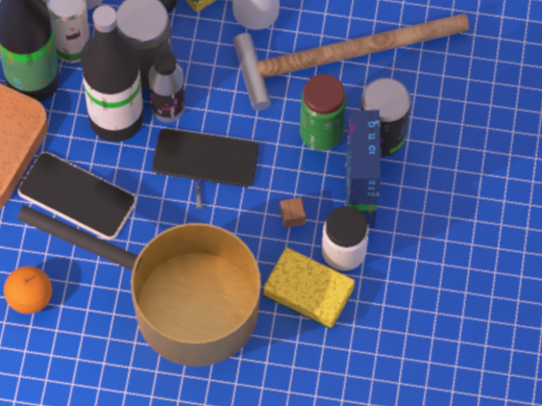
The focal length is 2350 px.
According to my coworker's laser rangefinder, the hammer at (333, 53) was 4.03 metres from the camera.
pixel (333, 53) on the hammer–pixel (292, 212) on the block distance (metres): 0.31
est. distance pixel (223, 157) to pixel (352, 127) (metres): 0.29
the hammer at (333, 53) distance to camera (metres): 4.03
